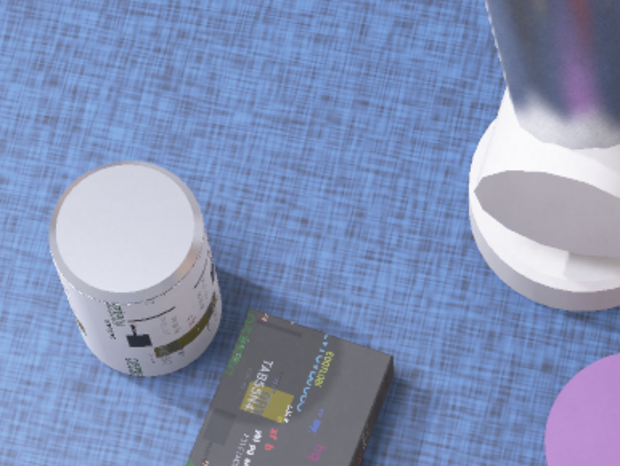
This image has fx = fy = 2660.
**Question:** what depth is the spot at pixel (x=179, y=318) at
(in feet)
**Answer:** 4.3ft

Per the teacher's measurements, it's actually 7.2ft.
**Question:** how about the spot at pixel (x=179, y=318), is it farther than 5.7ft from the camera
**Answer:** yes

